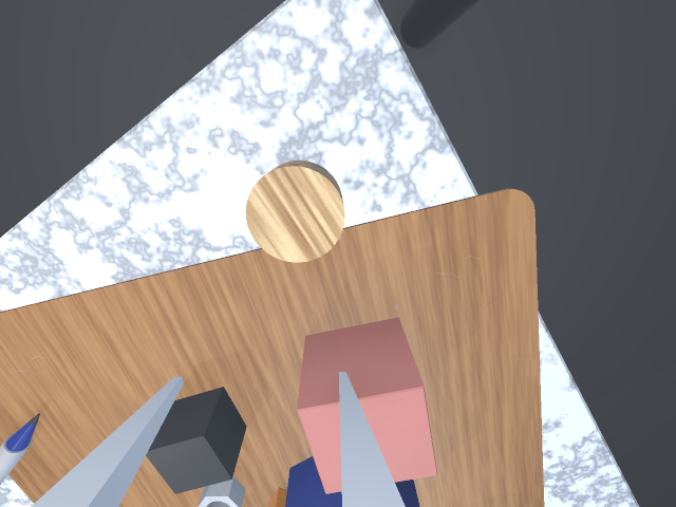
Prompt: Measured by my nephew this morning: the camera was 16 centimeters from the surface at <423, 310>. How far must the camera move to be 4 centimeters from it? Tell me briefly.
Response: That would be 12 centimeters.

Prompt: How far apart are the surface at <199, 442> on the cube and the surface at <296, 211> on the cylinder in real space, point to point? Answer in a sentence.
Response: The Euclidean distance from the surface at <199, 442> on the cube to the surface at <296, 211> on the cylinder measures 11.4 centimeters.

